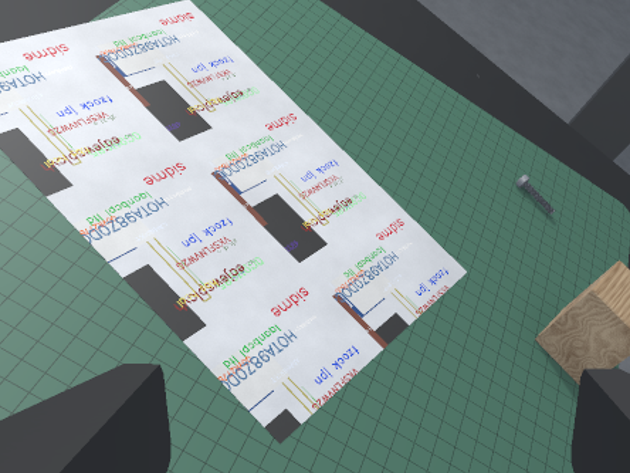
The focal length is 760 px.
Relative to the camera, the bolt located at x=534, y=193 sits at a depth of 62.4 centimeters.
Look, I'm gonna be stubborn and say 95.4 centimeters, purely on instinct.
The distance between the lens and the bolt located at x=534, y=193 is 62.4 centimeters.
